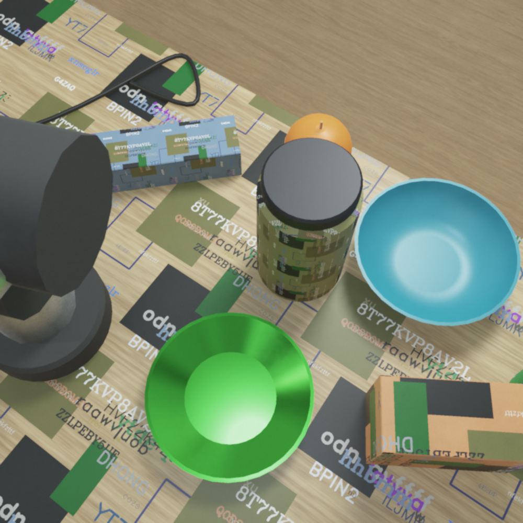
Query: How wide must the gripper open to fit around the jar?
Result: 3.1 in
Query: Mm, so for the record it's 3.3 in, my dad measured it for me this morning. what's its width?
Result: 3.3 in
